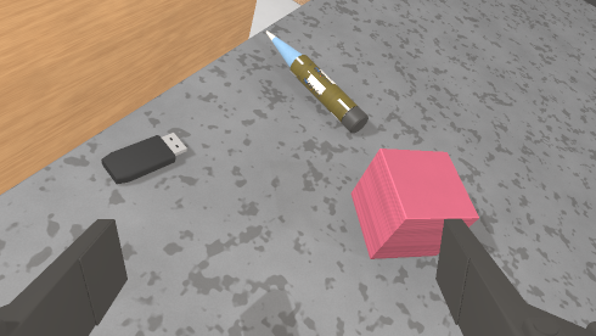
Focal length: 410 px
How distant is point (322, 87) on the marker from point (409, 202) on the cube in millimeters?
Measured point to point, point (409, 202) on the cube and point (322, 87) on the marker are 125 mm apart.
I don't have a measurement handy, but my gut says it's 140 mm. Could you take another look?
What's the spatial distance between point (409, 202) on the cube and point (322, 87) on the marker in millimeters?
Taking depth into account, point (409, 202) on the cube and point (322, 87) on the marker are 125 mm apart.
